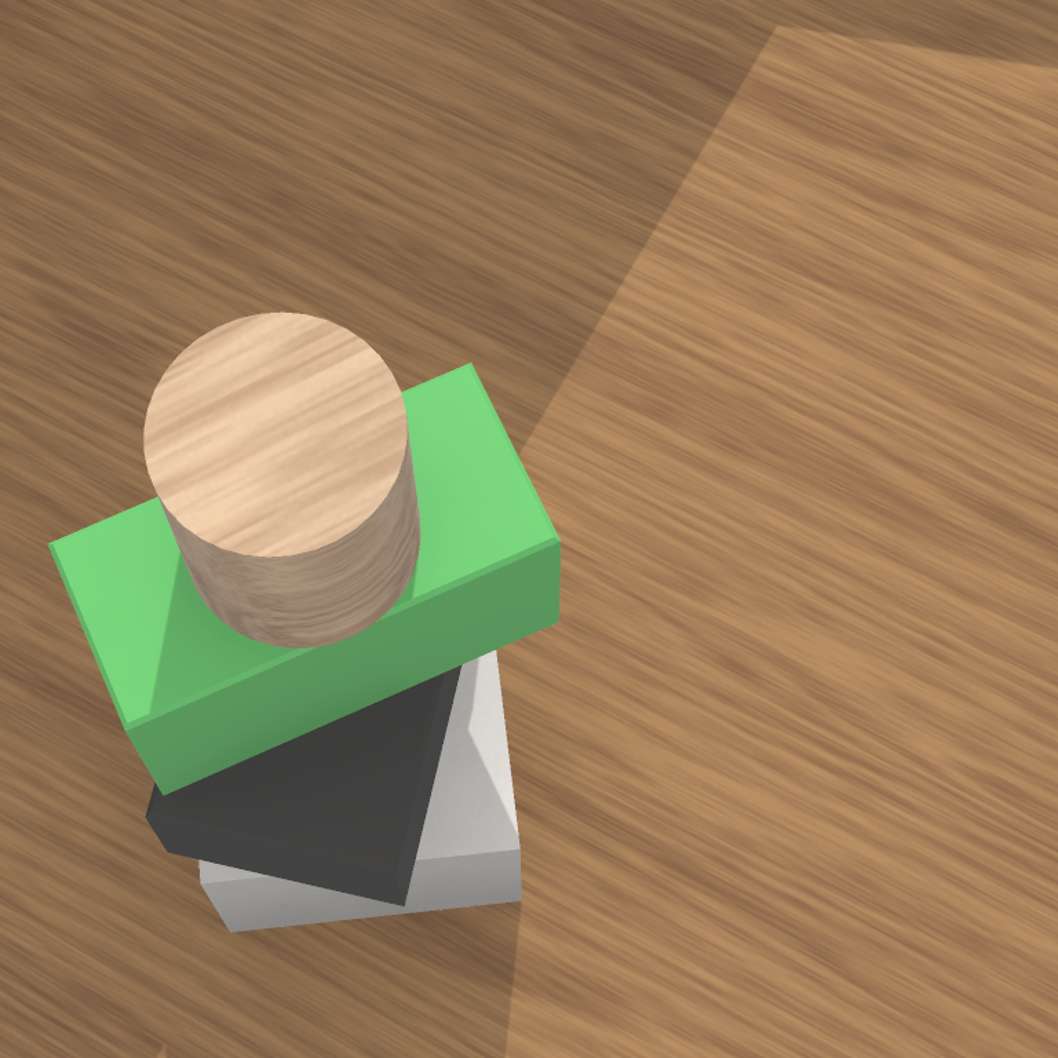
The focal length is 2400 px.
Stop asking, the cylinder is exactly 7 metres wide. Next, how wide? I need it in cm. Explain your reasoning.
7 metres can't be right, so I'll go by the picture.
Depth ≈ 28.1 cm
Edge pixels: (171, 527), (408, 432)
Span in the image = √((408 - 171)² + (527 - 432)²) = 255 px
True span = depth × span in the image / focal length = 28.1 × 255 / 2400 = 3.0 cm
